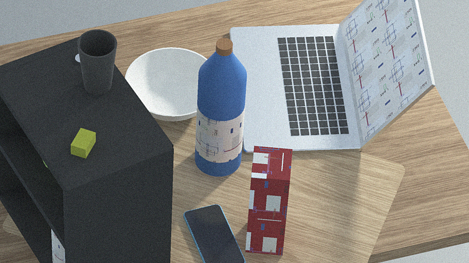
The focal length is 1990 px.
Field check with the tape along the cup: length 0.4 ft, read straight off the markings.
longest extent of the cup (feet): 0.4
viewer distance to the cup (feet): 11.9
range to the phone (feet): 12.9
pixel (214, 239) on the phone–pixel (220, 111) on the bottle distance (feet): 0.8
